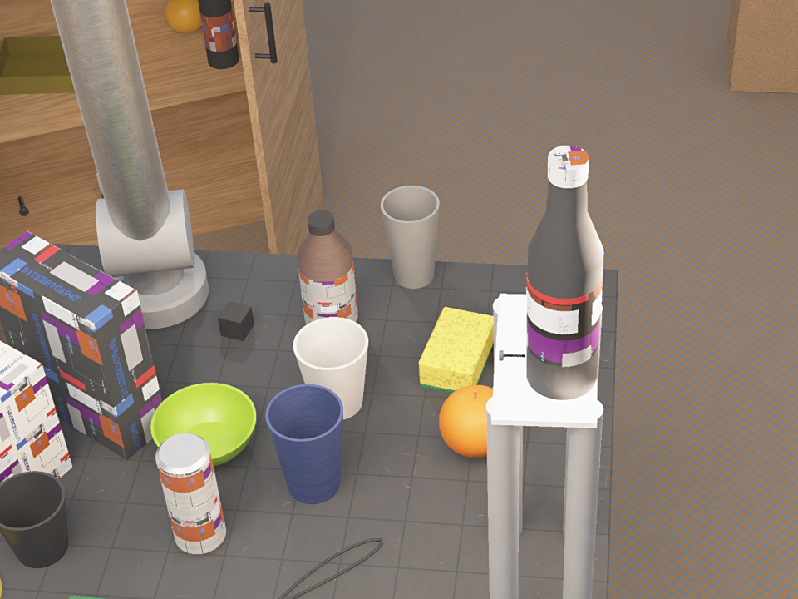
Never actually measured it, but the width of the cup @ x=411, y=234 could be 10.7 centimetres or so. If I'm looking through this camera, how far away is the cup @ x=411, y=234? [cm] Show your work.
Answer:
True span ≈ 5.9 cm
Edges: (386, 237), (436, 237)
Span in pixels = 436 - 386 = 50 px
Focal length ≈ 1530 px
Distance = focal length * true span / span in pixels = 1530 * 5.9 / 50 = 180.5 cm
